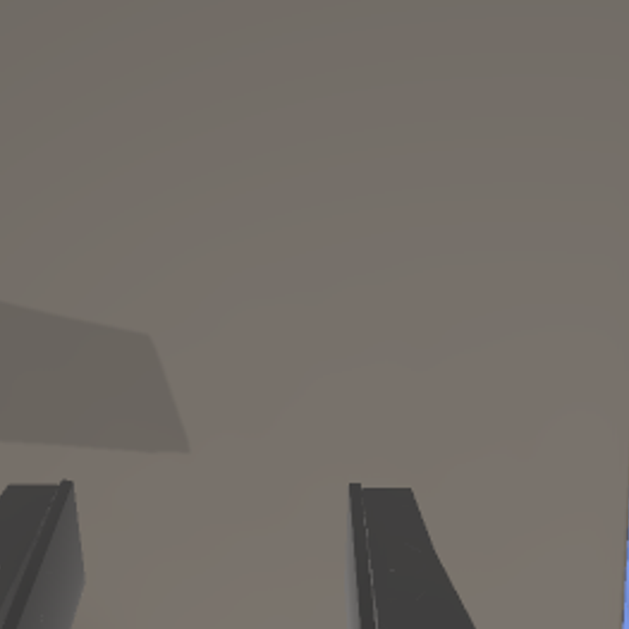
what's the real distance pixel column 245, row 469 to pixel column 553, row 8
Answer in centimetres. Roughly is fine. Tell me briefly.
Around 8 cm, point to point.
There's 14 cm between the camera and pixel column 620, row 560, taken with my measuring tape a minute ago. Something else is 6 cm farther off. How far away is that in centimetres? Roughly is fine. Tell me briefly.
Going by the figure you gave, it's 20 cm.
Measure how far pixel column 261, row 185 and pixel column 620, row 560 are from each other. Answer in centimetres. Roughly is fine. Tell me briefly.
It comes to 8 cm.
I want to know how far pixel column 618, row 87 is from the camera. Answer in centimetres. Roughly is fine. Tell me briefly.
13 cm from the camera.
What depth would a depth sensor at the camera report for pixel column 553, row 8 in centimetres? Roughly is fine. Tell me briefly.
That's 13 cm.
